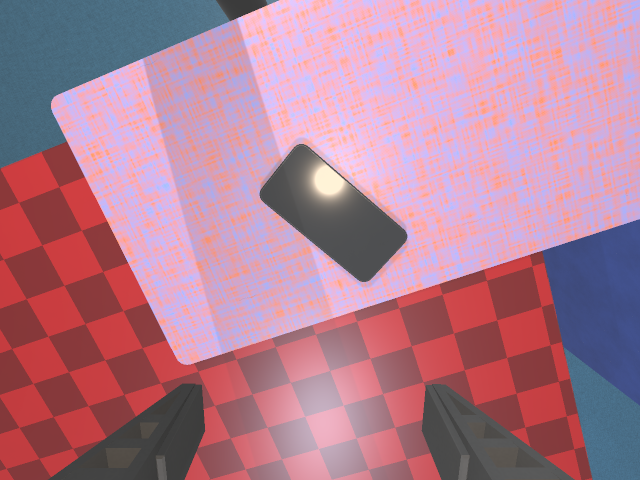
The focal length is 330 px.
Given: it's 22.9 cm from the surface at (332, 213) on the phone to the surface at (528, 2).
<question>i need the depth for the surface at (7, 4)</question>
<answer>About 83.4 cm</answer>
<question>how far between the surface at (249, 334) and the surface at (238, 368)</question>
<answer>About 4.2 cm</answer>
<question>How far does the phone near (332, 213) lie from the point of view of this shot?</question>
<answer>About 29.8 cm</answer>
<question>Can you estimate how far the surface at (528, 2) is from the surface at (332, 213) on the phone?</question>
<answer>22.9 cm</answer>
